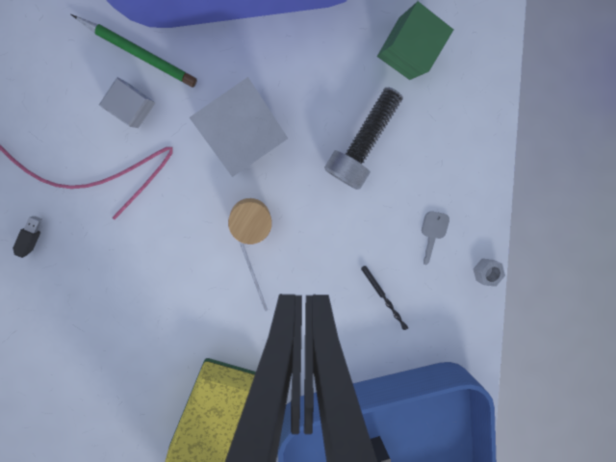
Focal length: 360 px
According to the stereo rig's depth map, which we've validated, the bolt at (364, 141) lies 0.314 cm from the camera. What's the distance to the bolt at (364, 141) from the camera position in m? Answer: That 0.314 cm doesn't fit this picture. I'd estimate 0.314 m.
